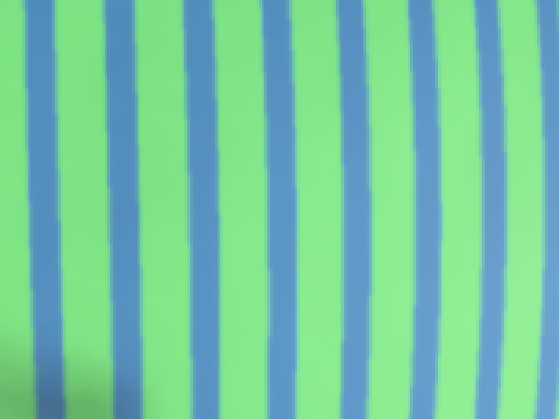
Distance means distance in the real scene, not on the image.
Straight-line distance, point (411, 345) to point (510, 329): 2.7 centimetres.
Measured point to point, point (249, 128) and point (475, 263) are 6.4 centimetres apart.
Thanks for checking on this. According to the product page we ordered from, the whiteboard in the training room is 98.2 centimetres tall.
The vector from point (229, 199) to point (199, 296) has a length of 2.3 centimetres.
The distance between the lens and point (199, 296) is 18.5 centimetres.
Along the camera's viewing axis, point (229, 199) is 18.5 centimetres out.
